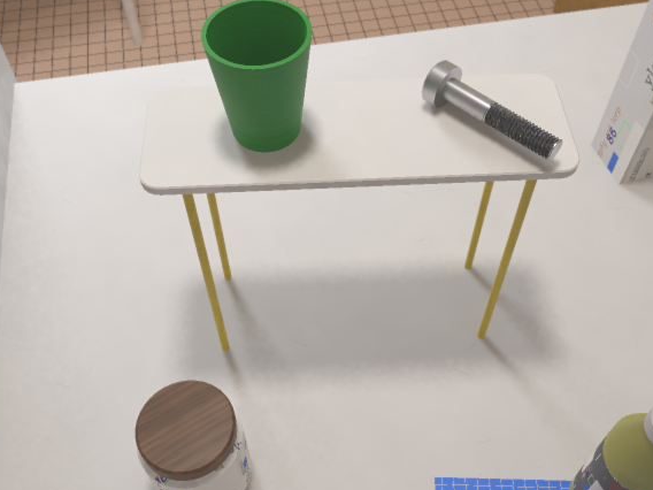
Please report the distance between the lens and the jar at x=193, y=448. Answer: 518 mm
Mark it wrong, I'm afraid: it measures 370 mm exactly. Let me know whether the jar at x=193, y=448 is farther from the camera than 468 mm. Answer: nope
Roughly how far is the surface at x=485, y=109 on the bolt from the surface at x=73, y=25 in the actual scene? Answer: 1288 mm
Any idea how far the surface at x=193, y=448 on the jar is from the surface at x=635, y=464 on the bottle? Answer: 210 mm
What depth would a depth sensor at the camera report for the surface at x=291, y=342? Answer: 481 mm
